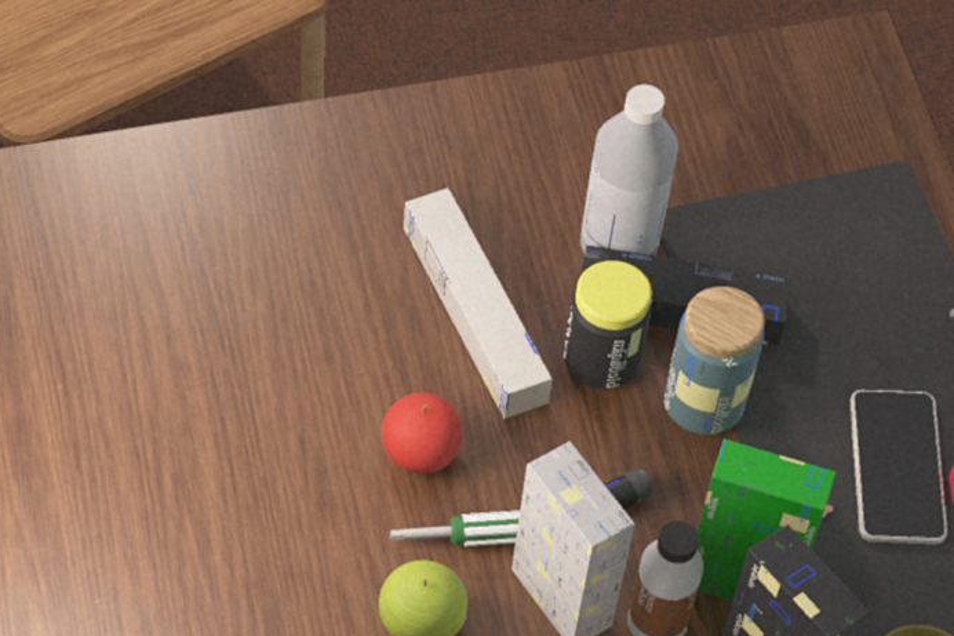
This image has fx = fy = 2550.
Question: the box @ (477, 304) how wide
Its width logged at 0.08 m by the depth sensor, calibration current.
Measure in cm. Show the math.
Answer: Physical size ≈ 8.0 cm (your figure)
Answer: 8.0 cm
